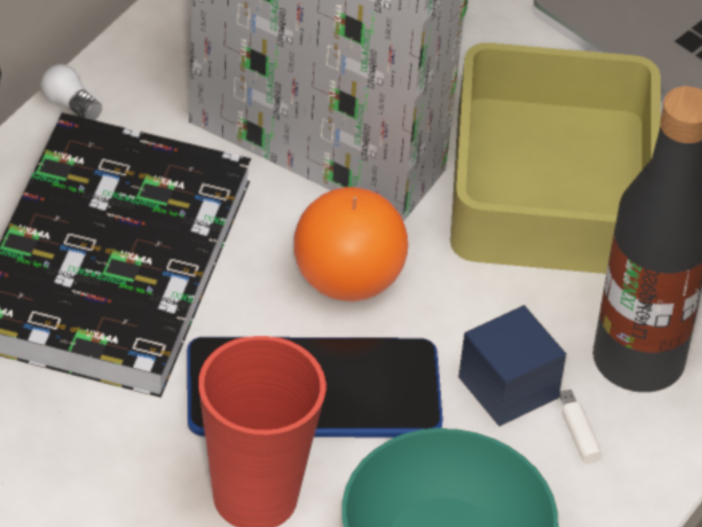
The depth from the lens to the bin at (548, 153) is 6.9 feet.
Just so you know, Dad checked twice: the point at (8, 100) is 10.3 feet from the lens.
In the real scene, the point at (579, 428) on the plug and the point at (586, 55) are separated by 1 foot, point to point.
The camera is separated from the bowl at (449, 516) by 6.2 feet.
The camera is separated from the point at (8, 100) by 10.3 feet.
